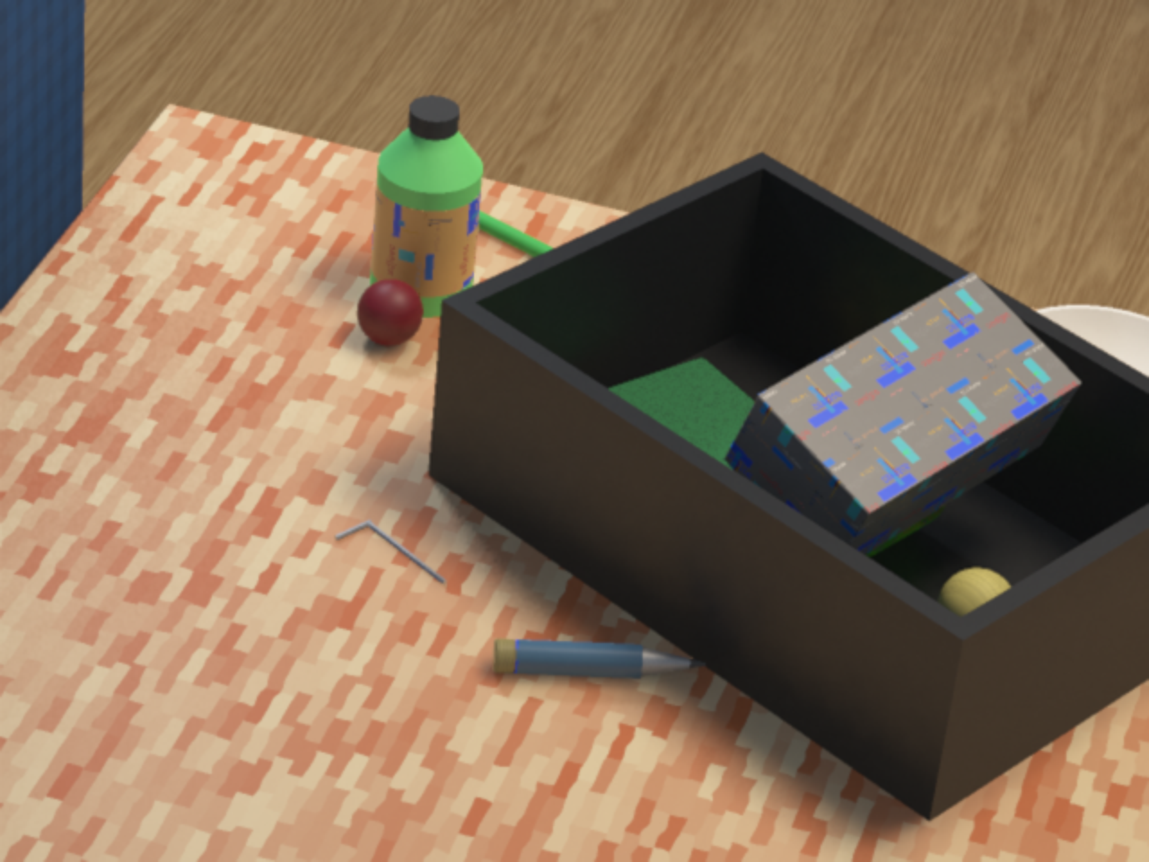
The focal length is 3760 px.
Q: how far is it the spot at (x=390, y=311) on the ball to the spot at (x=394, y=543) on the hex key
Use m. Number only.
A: 0.19
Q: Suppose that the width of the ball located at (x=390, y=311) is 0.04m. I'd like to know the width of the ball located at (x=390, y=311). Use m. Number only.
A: 0.04
